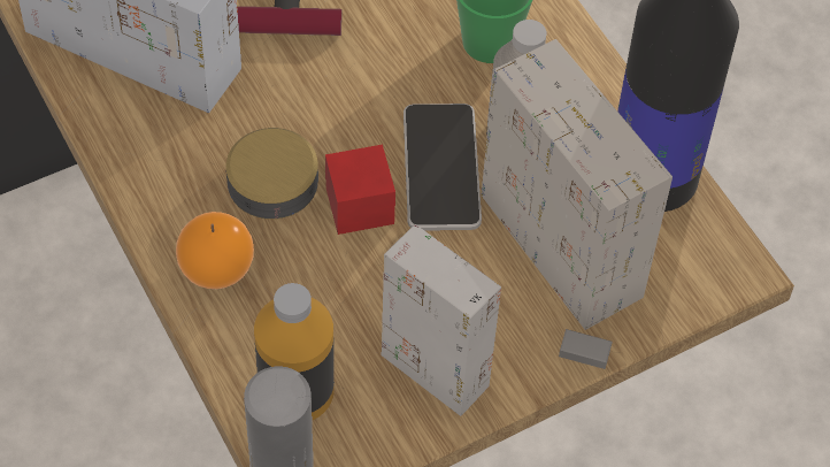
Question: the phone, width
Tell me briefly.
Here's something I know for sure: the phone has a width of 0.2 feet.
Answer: Measured across, the phone comes to 0.2 feet.

